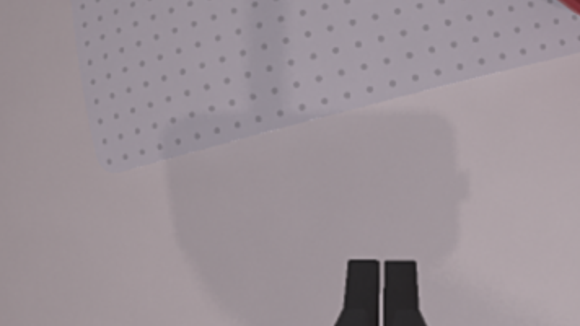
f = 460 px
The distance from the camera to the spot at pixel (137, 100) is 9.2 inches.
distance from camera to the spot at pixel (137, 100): 9.2 inches.
